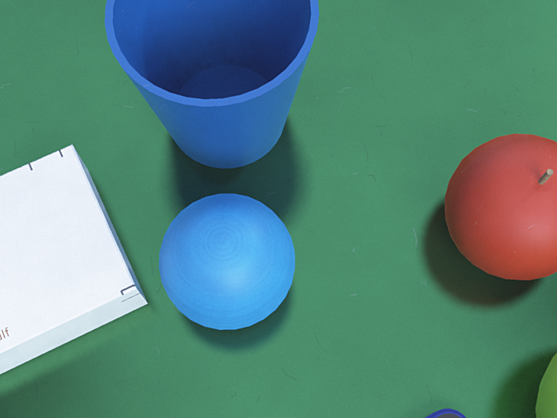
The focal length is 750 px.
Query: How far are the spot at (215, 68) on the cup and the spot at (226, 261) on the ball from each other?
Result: approx 12.6 centimeters
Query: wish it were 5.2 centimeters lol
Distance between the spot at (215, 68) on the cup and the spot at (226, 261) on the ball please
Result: Close to 12.6 centimeters.
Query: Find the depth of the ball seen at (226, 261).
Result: I'd estimate 28.5 centimeters.
